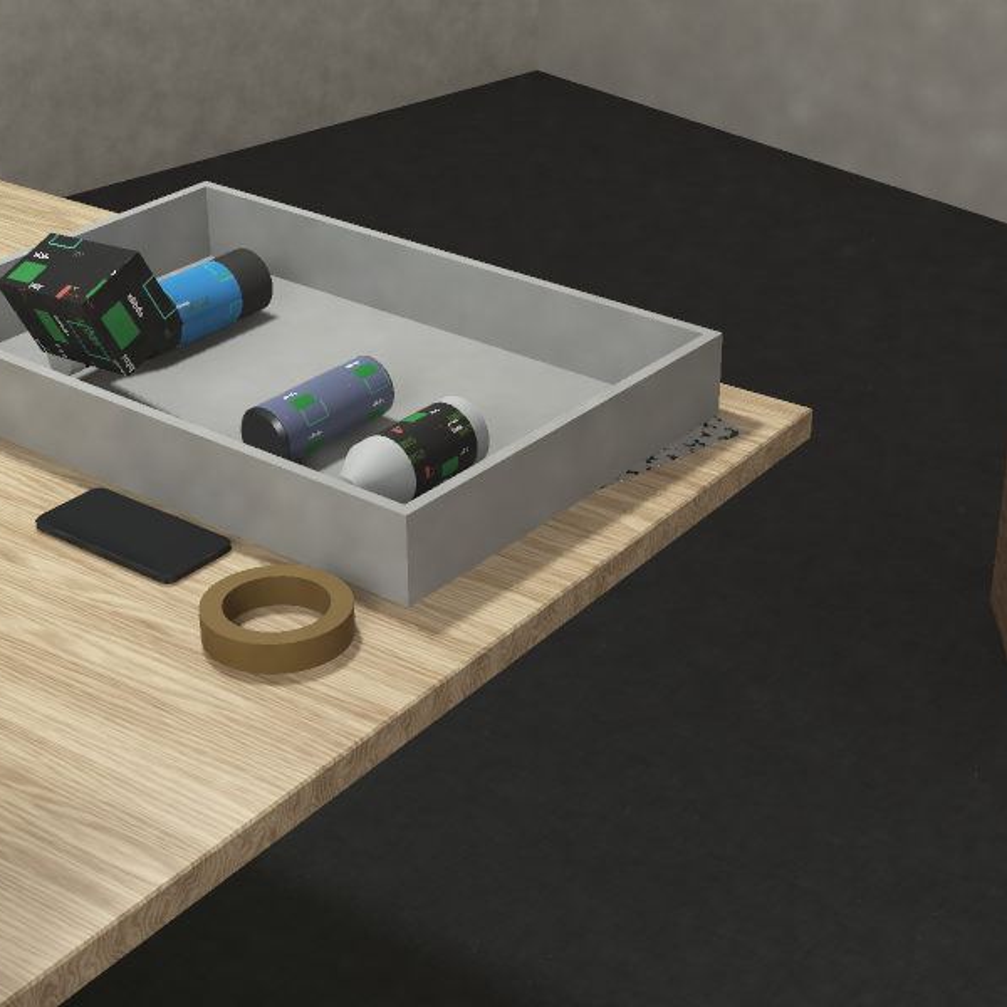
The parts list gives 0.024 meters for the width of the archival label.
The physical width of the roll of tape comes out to 0.1 meters.
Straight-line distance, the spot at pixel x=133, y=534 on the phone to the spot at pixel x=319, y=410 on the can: 0.19 meters.
